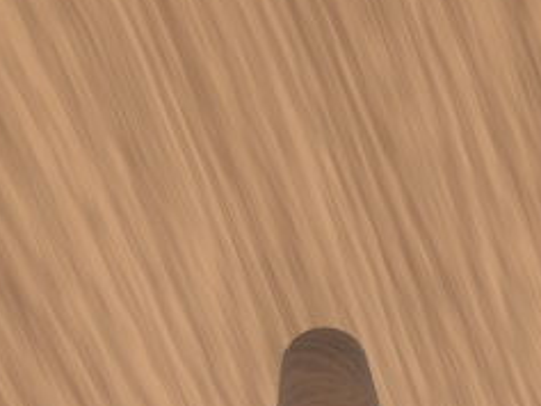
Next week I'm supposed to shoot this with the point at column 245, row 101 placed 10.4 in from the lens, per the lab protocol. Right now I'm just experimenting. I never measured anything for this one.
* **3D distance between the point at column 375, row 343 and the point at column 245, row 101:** 3 in
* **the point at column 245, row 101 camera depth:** 9.8 in
